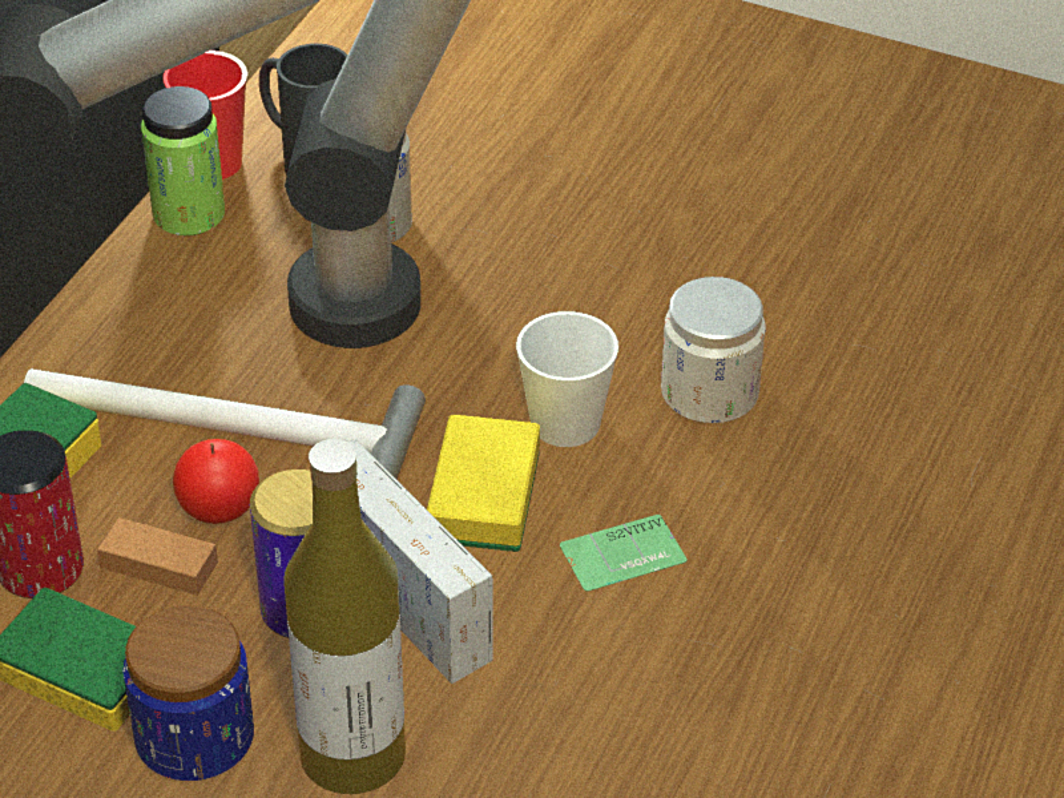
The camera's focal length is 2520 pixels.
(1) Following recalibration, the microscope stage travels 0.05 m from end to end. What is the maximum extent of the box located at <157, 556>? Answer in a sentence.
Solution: It measures roughly 0.09 m.
